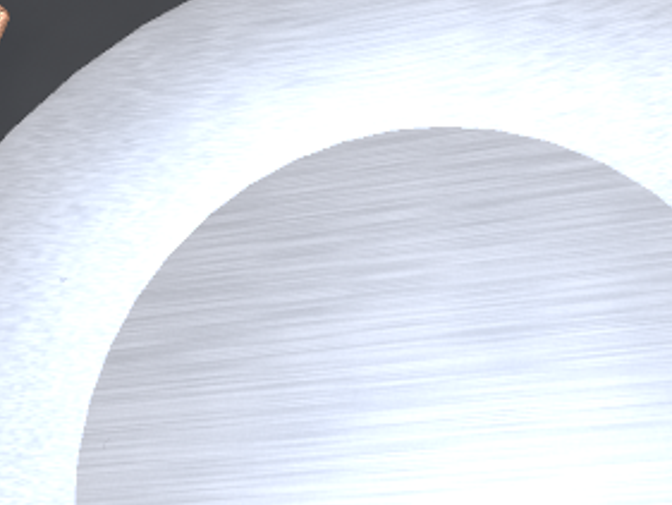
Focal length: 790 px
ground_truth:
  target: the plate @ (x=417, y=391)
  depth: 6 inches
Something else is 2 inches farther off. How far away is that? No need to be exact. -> 8 inches
